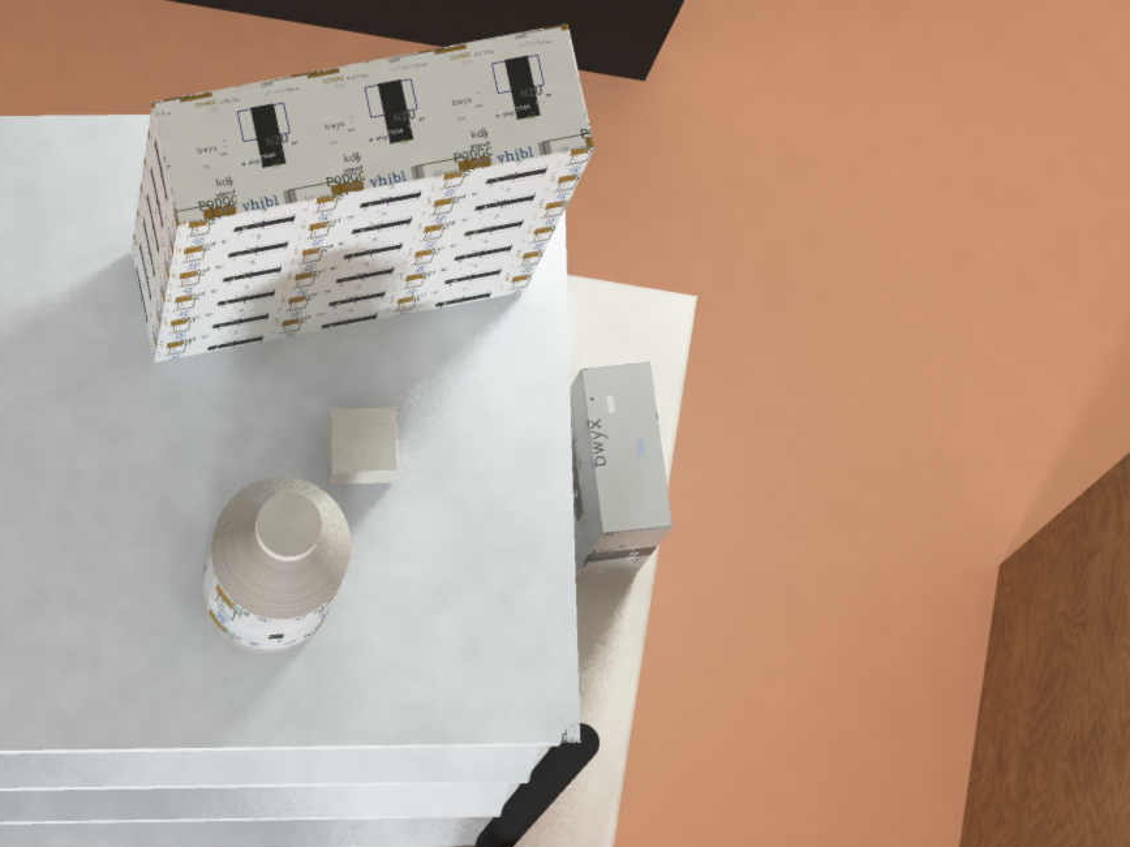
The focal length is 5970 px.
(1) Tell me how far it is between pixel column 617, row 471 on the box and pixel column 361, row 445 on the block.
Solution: 1.3 ft
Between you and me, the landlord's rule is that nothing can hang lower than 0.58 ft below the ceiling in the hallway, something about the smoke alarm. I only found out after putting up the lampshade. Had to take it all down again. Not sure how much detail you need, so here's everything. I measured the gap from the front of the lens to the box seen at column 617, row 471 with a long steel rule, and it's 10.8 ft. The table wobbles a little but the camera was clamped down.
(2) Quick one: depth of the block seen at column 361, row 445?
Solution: 9.6 ft
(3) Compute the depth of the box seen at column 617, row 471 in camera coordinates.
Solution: 10.8 ft
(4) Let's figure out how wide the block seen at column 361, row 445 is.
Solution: 0.1 ft
